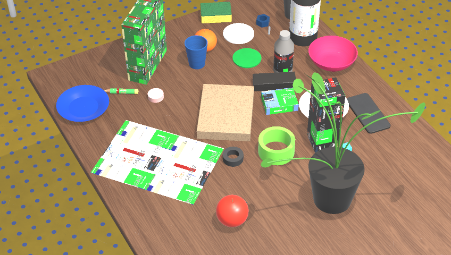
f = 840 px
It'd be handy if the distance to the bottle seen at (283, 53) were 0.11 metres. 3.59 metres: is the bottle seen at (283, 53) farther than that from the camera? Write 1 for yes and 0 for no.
0
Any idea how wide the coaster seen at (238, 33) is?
0.09 metres.
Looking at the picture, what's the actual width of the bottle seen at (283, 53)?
0.06 metres.
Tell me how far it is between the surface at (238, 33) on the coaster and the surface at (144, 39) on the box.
0.37 metres.
